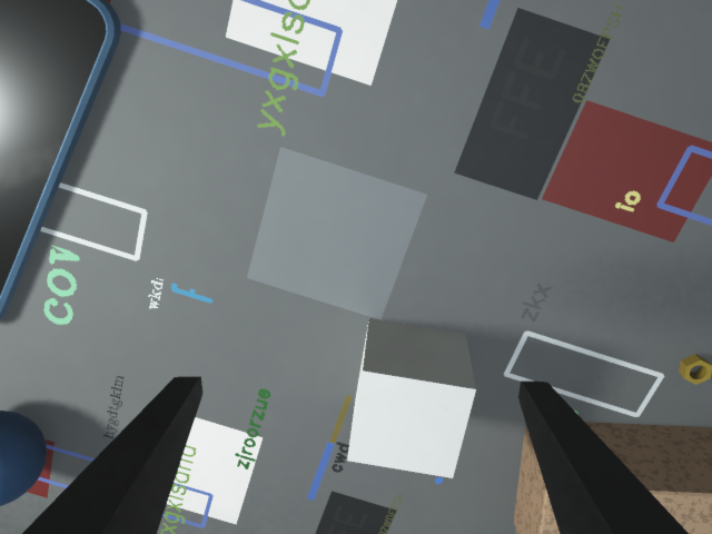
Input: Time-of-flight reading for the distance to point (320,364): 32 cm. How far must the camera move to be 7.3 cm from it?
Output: 24.7 cm
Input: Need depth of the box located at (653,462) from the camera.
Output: 29 cm
